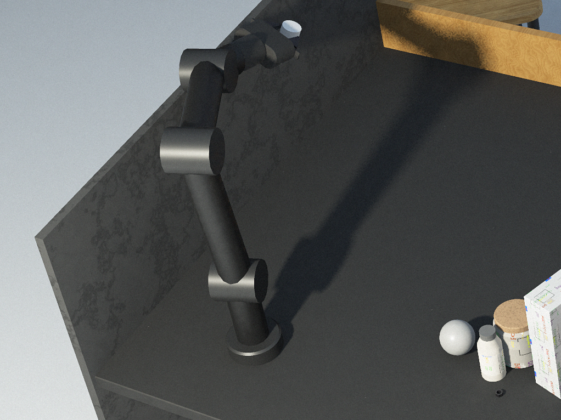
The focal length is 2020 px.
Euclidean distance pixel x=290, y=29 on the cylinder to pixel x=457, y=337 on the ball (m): 0.72
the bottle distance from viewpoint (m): 3.66
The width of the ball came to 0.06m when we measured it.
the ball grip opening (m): 0.06
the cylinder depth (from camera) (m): 3.7
